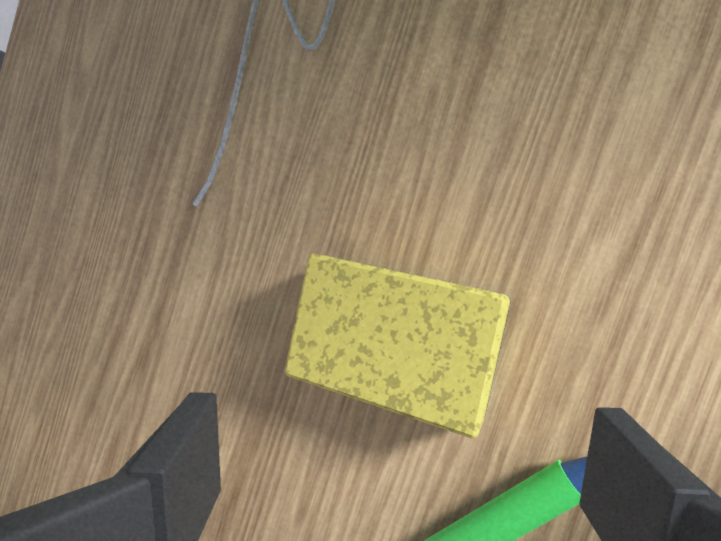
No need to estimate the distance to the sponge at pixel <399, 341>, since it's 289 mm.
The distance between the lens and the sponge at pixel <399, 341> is 289 mm.
